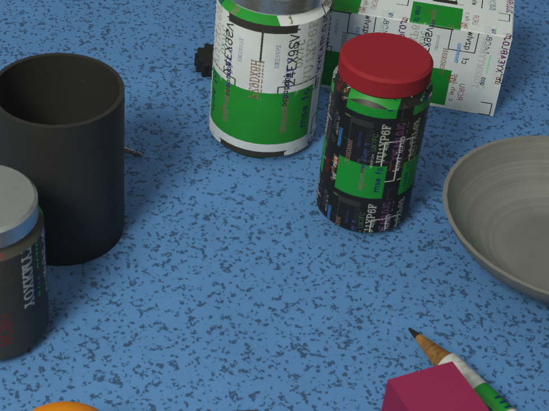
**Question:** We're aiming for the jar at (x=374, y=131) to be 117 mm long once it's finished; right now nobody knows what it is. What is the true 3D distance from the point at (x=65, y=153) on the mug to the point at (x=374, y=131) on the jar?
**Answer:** That's roughly 198 mm.

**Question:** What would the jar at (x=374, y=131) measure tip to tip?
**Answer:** around 137 mm

